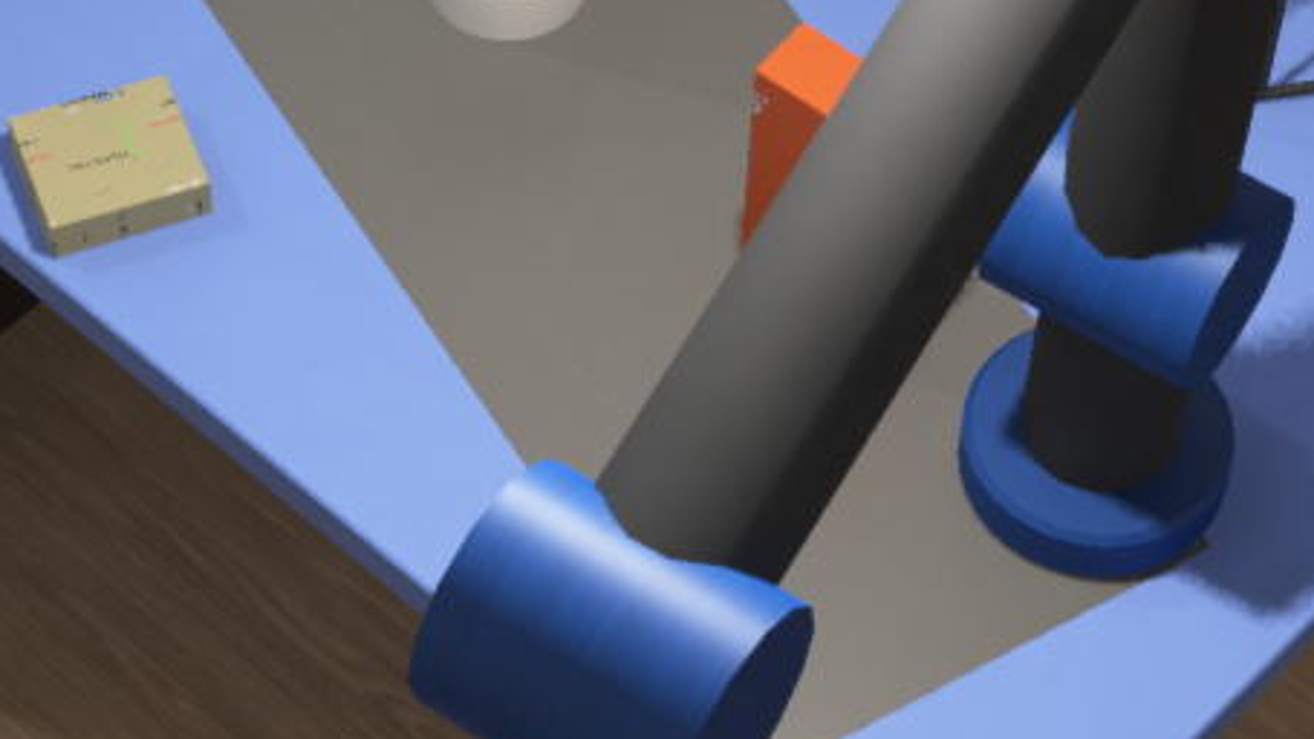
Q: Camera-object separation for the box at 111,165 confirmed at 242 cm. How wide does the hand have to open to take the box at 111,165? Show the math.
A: Depth = 242.0 cm (given)
Edge pixels: (26, 189), (193, 141)
Size in the image = √((193 - 26)² + (189 - 141)²) = 174 px
Focal length ≈ 4820 px
Real size = depth · size in the image / focal length = 242.0 · 174 / 4820 = 8.7 cm
